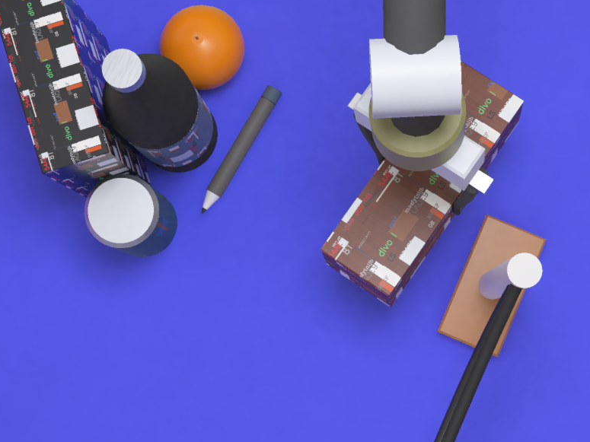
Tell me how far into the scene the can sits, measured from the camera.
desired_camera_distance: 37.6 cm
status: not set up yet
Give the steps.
Real size ~ 6.3 cm
Endpoints: (114, 248), (147, 183)
Size in pixels = sqrt((147 - 114)**2 + (248 - 183)**2) = 73 px
Focal length ~ 1280 px
Depth = focal length * real size / size in pixels = 1280 * 6.3 / 73 = 110.5 cm
